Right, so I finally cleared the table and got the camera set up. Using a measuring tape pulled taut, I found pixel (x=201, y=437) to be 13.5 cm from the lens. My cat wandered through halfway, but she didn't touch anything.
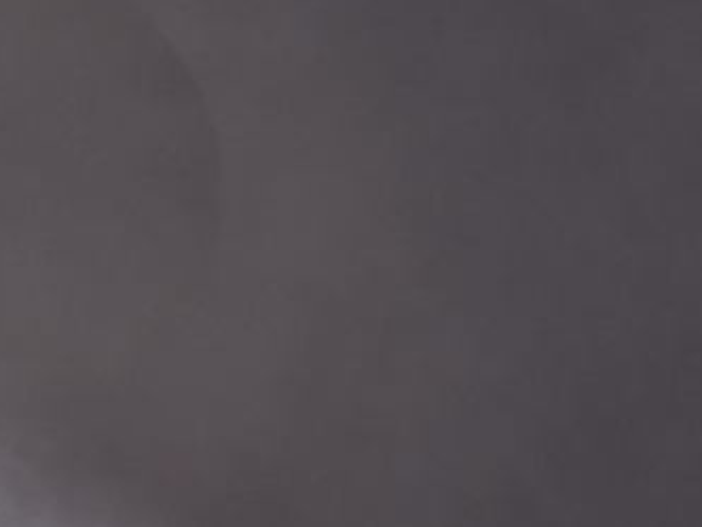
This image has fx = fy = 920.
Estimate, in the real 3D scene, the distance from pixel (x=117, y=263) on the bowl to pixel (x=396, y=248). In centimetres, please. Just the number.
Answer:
4
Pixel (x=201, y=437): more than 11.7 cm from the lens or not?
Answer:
yes
